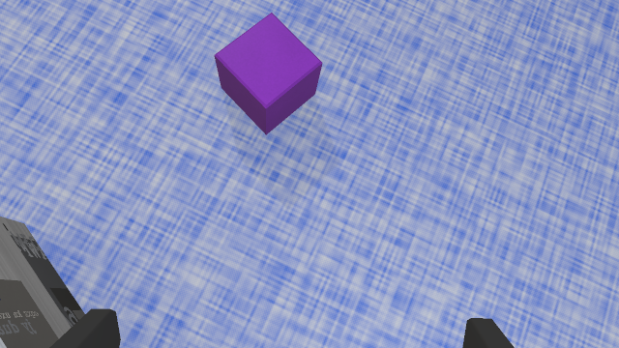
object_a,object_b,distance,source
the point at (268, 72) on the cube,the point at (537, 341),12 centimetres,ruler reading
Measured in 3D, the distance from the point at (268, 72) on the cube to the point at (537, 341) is 12 centimetres.
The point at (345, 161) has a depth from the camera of 15 centimetres.
